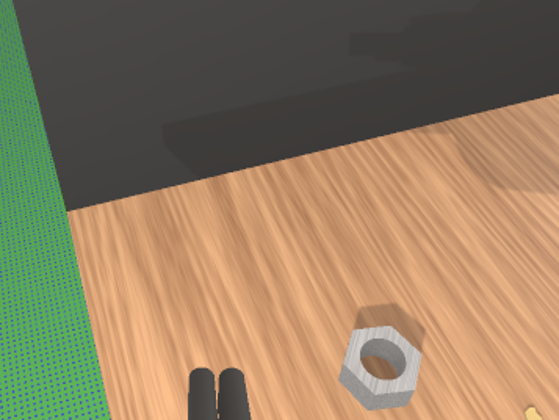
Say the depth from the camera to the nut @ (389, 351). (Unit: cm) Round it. 38 cm
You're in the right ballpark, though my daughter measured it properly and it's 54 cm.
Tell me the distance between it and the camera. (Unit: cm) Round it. 54 cm
